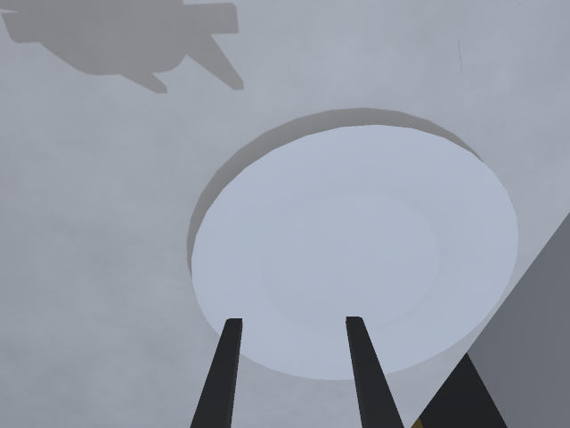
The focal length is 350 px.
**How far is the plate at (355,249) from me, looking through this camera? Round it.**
0.3 m.

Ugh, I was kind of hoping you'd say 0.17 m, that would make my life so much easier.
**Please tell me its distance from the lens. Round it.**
0.3 m, roughly.

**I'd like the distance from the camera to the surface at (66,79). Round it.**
Maybe 0.23 m.

